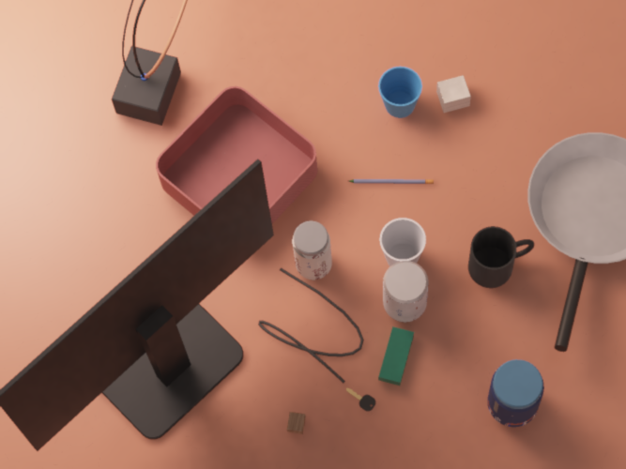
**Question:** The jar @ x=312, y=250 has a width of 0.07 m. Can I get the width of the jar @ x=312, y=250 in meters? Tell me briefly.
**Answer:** Width-wise, the jar @ x=312, y=250 comes in at 0.07 m.

